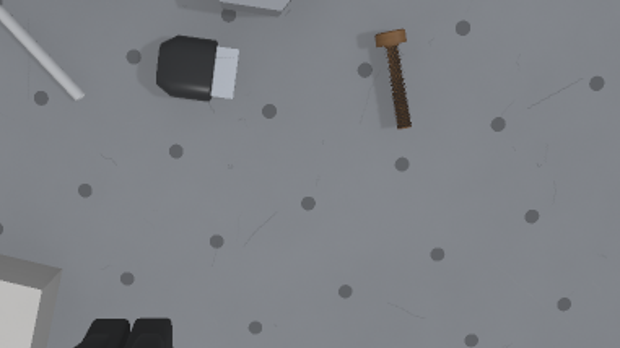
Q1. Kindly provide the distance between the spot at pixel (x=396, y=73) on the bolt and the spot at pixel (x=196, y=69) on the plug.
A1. Approximately 7.6 centimetres

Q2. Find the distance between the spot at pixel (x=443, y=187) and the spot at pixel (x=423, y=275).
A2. Approximately 3.8 centimetres

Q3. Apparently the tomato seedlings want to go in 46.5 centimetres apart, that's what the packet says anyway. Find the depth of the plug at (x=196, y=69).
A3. Approximately 21.3 centimetres

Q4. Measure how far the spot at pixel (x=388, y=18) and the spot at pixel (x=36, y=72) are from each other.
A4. Approximately 14 centimetres

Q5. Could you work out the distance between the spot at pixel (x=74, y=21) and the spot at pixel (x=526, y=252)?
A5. Approximately 20.5 centimetres

